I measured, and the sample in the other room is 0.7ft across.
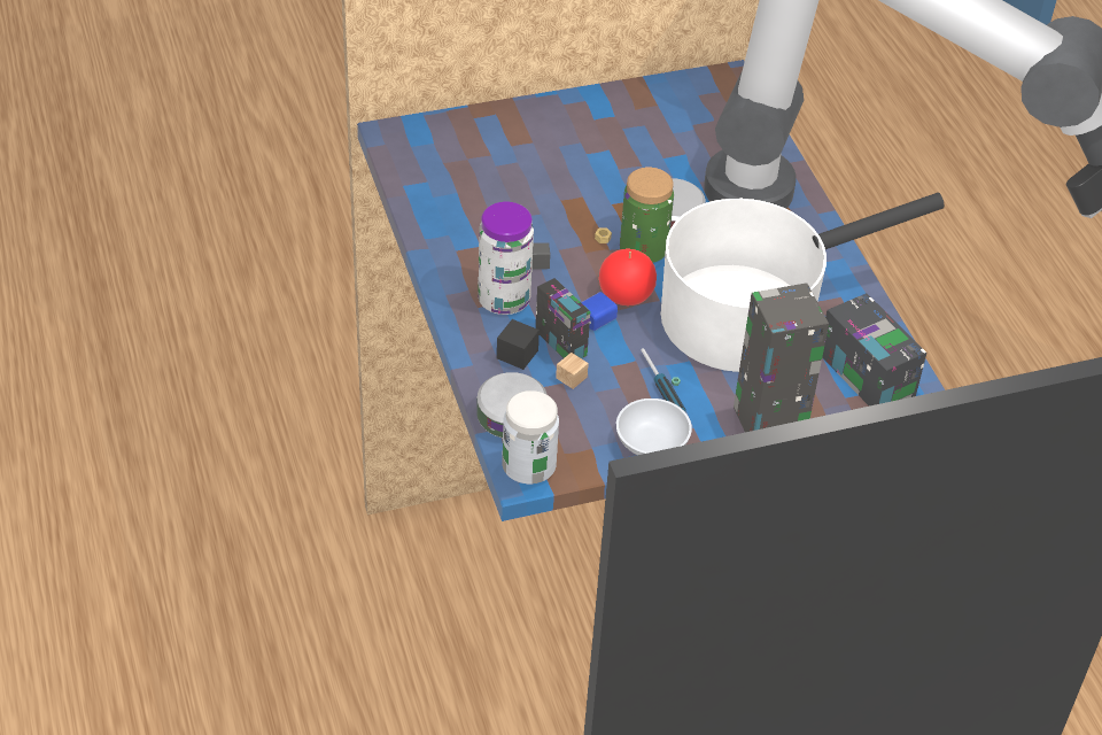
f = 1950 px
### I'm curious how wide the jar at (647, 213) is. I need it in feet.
Approximately 0.2ft.

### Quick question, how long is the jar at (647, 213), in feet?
Around 0.4ft, longest side.

